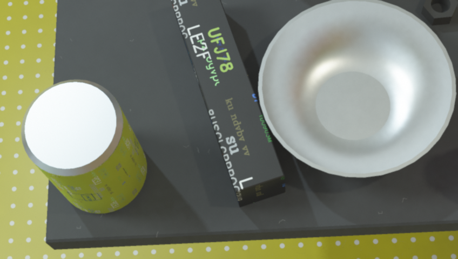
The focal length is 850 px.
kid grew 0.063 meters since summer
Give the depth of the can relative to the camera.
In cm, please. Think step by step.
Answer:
Real size ≈ 7.2 cm
Edge pixels: (50, 180), (122, 113)
Apparent size = √((122 − 50)² + (180 − 113)²) = 98 px
Distance = focal length × real size / apparent size = 850 × 7.2 / 98 = 62.4 cm
